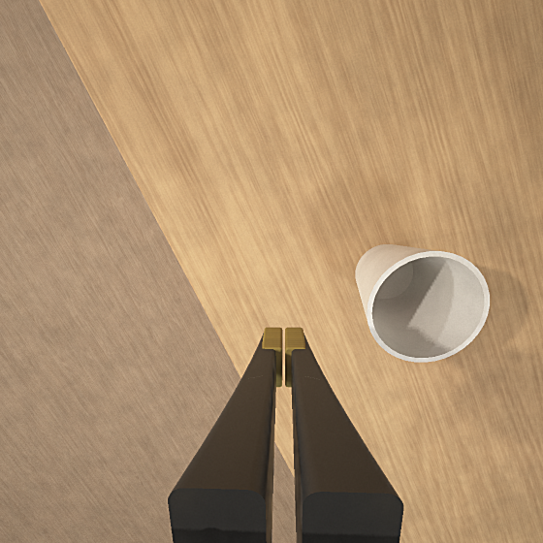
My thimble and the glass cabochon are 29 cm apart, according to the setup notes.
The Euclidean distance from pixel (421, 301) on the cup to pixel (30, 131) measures 102.5 cm.
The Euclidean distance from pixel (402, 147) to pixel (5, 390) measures 137.5 cm.
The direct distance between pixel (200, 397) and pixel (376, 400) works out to 84.6 cm.
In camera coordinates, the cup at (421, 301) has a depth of 23.2 cm.
